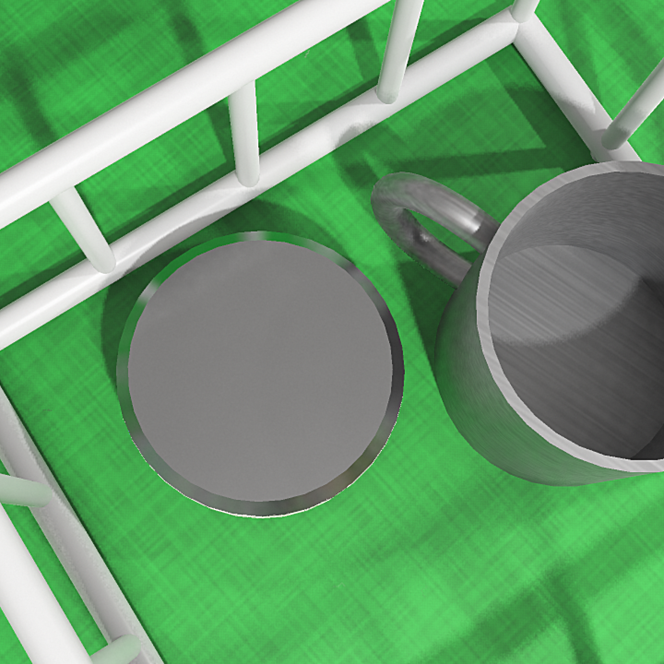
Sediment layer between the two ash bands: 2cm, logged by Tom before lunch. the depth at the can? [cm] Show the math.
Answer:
True size ≈ 8.4 cm
Edges: (158, 474), (361, 272)
Size in the image = √((361 - 158)² + (474 - 272)²) = 286 px
Focal length ≈ 1070 px
Depth = focal length × true size / size in the image = 1070 × 8.4 / 286 = 31.4 cm
